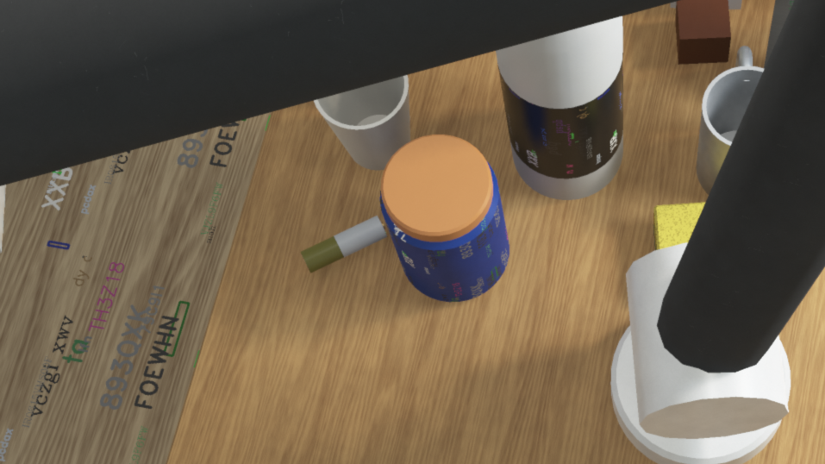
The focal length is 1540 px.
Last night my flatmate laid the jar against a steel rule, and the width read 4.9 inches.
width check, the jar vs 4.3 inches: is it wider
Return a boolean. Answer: True
